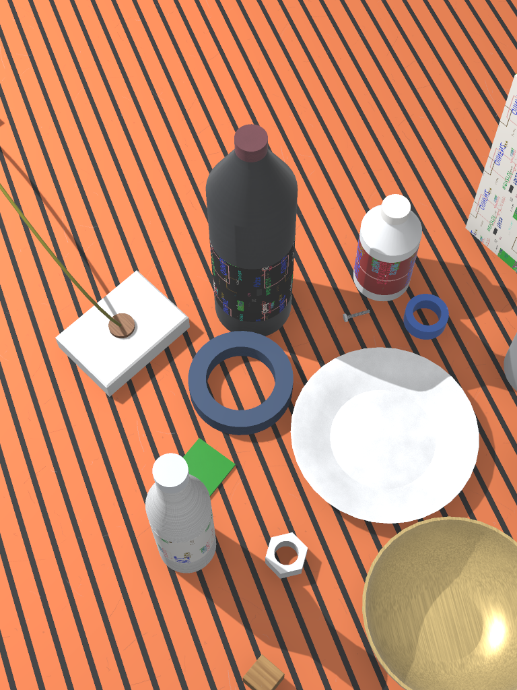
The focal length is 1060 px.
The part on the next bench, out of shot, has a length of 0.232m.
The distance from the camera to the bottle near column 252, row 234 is 1.001m.
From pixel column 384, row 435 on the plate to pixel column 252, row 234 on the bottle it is 0.285m.
